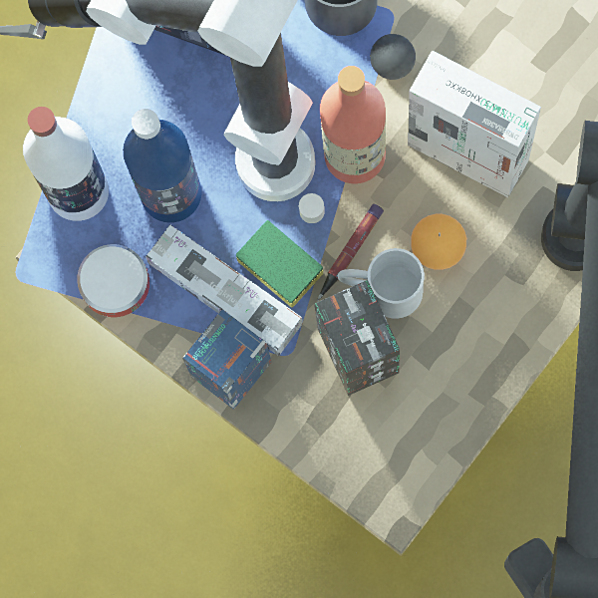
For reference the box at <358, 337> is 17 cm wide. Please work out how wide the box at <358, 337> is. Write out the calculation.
Physical size ~ 17.0 cm (from the question)
No estimate is needed, so the answer is 17.0 cm.
